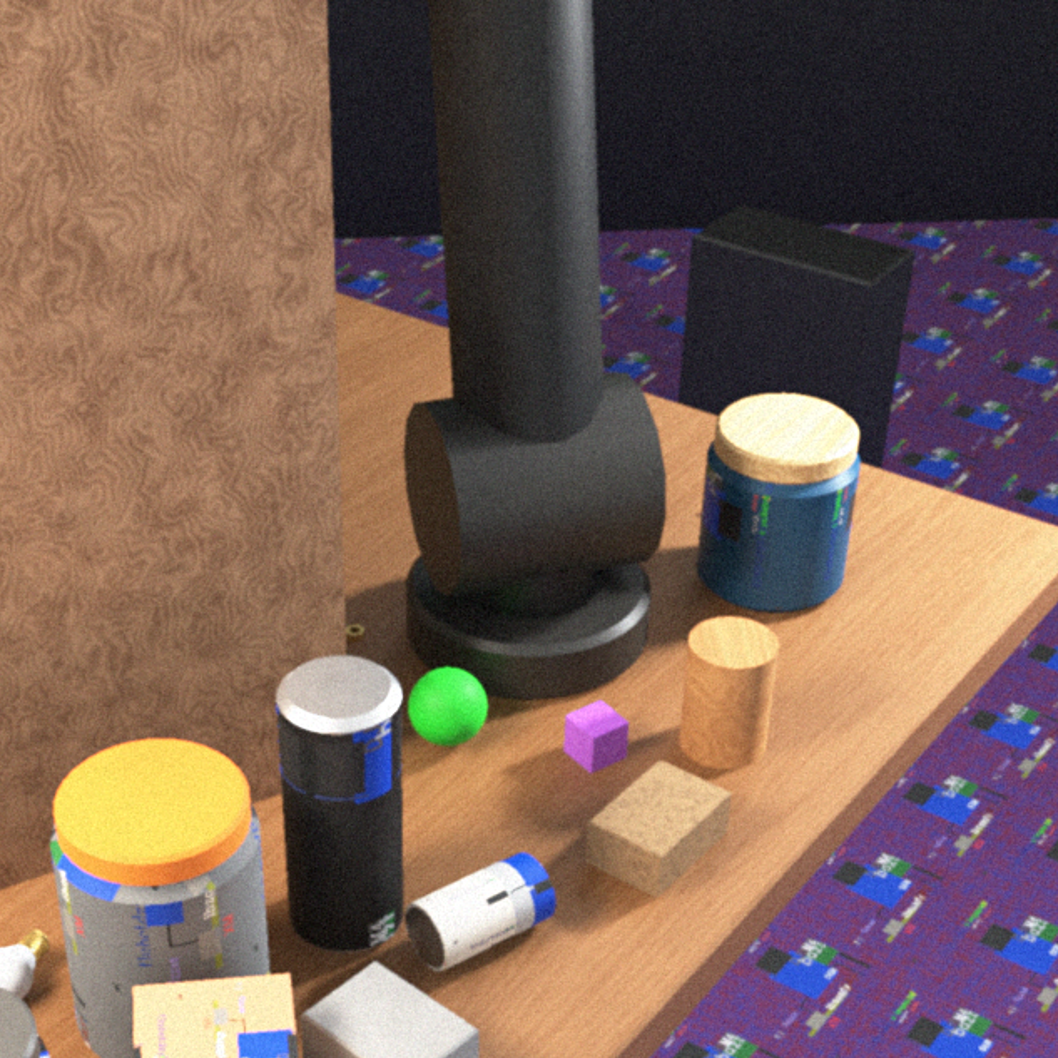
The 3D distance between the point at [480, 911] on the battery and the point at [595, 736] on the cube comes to 14.8 centimetres.
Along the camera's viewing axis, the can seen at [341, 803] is 87.3 centimetres out.
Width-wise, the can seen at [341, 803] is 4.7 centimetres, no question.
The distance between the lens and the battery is 83.6 centimetres.
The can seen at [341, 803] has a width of 4.7 centimetres.
